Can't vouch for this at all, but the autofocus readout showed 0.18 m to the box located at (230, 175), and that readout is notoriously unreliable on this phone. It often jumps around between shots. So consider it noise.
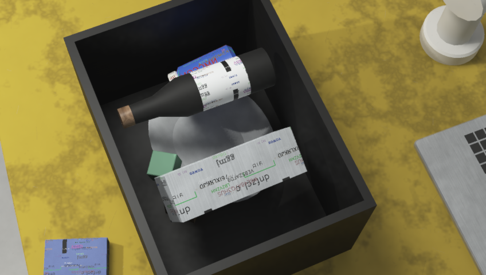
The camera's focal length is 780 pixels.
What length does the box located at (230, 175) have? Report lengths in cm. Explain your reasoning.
Distance from the camera ≈ 111.2 cm
Endpoints: (163, 202), (299, 149)
Size in the image = √((299 − 163)² + (202 − 149)²) = 146 px
Physical size = distance from the camera × size in the image ÷ focal length = 111.2 × 146 ÷ 780 = 20.8 cm
